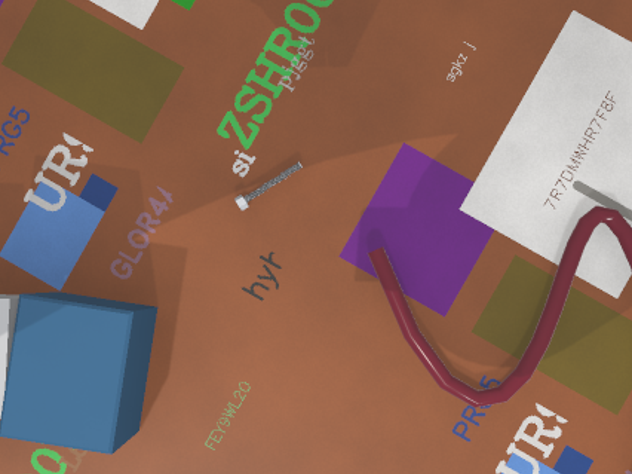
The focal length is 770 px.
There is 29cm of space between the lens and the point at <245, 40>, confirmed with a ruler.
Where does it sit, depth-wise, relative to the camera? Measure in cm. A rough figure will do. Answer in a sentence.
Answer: The depth is 29cm.
